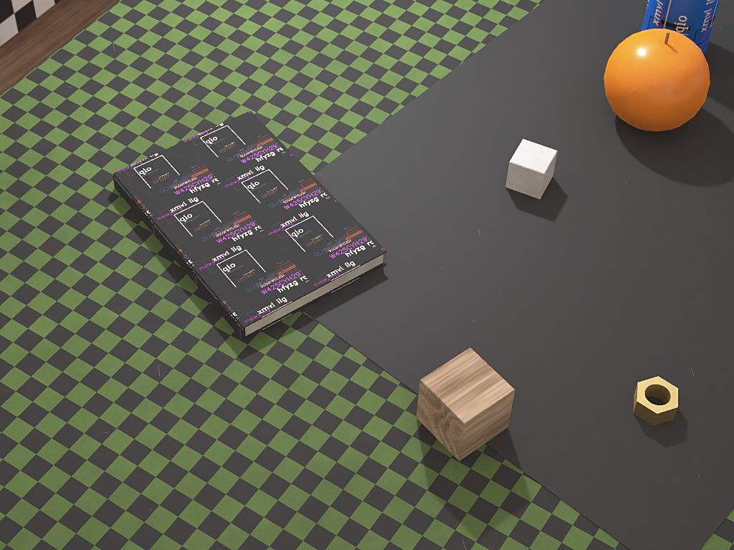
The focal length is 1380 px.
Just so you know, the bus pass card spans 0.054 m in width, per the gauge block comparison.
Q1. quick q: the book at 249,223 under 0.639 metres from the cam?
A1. No.

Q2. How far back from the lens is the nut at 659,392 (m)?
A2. 0.885 metres.

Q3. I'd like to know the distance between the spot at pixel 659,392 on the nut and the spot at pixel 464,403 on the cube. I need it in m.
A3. 0.139 metres.

